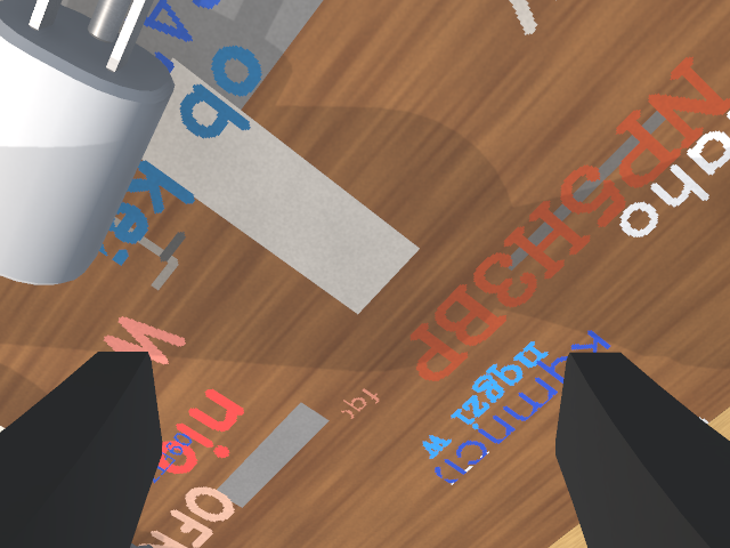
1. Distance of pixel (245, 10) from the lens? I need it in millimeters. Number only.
133
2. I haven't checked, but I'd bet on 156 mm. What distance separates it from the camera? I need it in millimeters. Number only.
133
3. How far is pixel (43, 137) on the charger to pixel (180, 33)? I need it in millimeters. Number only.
36
